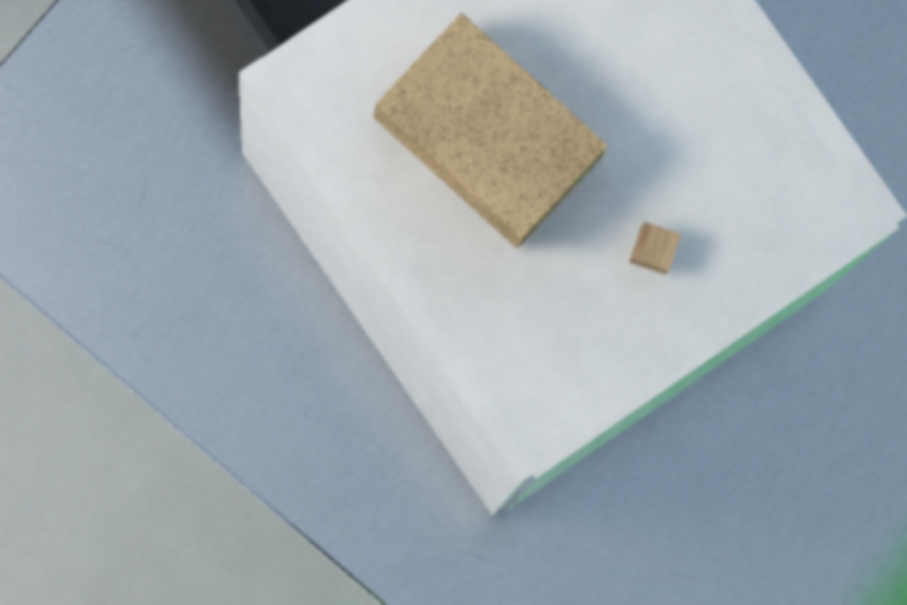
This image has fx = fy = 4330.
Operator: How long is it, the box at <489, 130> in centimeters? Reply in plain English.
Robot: I'd put the box at <489, 130> at 13 cm.
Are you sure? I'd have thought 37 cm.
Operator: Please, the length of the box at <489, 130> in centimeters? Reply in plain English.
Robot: 13 cm end to end.
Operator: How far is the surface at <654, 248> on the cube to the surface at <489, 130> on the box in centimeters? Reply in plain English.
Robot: Roughly 13 cm.
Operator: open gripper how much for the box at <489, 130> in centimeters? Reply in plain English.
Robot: 9 cm or so.
